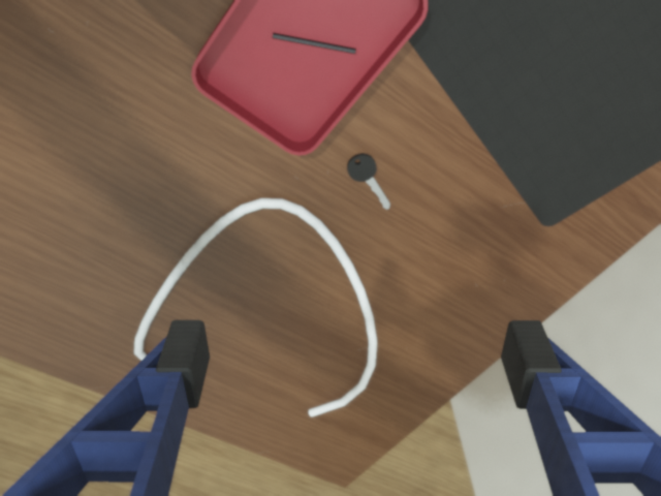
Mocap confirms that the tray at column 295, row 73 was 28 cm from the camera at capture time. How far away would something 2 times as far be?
That comes to 56 cm.

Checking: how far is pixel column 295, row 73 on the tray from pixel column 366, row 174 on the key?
Straight line: 6.5 cm.

